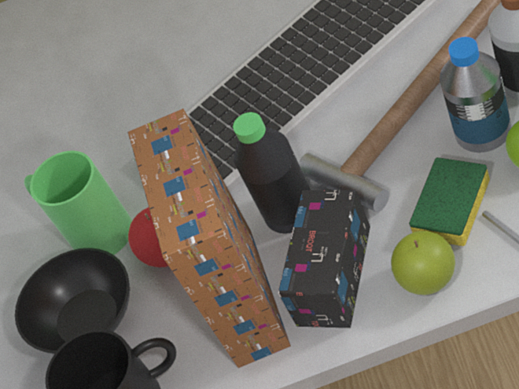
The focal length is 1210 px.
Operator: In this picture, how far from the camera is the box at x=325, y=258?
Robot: 1.21 m
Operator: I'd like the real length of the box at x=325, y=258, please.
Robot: 0.14 m
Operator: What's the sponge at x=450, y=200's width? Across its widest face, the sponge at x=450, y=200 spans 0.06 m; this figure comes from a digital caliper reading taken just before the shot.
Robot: 0.06 m
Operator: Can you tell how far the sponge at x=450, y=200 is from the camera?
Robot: 1.18 m
